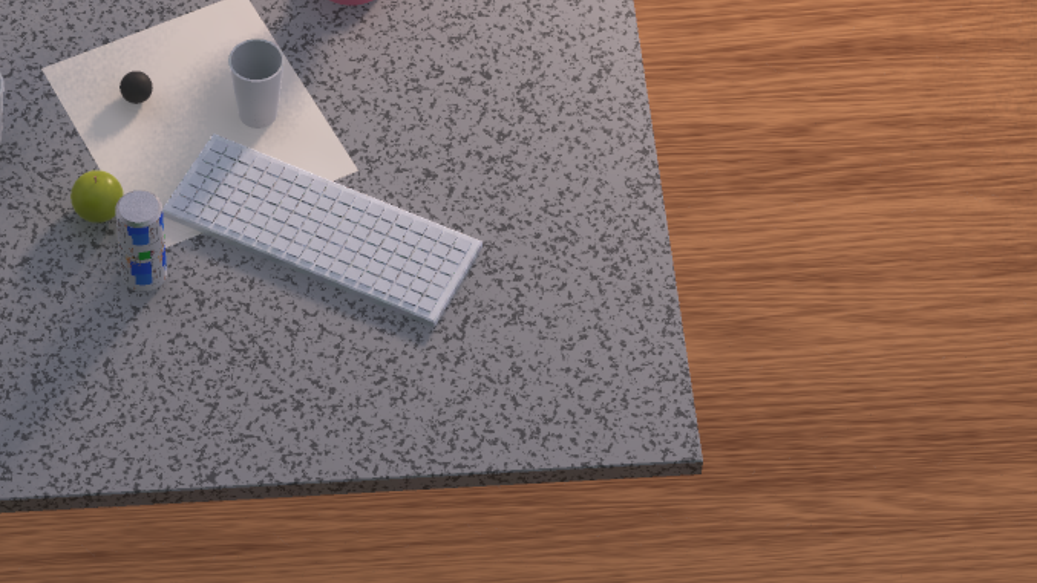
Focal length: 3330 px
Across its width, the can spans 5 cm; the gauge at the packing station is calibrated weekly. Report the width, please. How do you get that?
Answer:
Actual size ≈ 5.0 cm, as given
No estimate is needed, so the answer is 5.0 cm.
